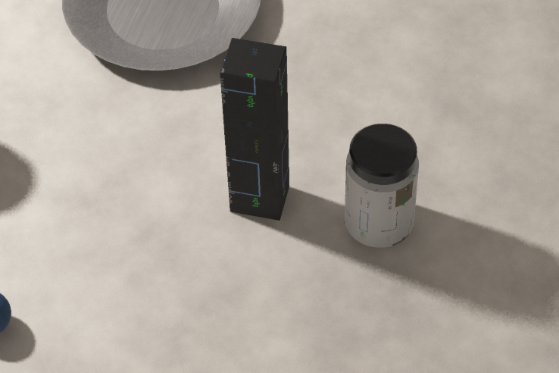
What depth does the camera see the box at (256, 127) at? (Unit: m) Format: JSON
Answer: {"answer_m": 1.28}
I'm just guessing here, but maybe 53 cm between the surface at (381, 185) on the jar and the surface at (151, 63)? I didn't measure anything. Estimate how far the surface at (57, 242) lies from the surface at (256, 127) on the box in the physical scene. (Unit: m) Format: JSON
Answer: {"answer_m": 0.22}
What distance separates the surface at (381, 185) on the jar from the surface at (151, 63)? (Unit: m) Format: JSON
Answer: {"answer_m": 0.29}
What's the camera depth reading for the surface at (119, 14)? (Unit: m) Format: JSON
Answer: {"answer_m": 1.52}
